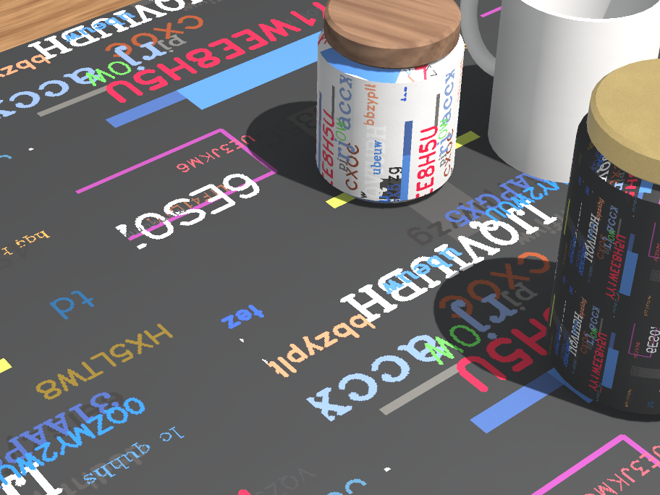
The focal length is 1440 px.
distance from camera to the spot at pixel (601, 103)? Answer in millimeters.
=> 591mm
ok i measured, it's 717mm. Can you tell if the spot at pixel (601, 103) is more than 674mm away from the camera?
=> yes
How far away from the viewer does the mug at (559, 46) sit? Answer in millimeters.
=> 892mm
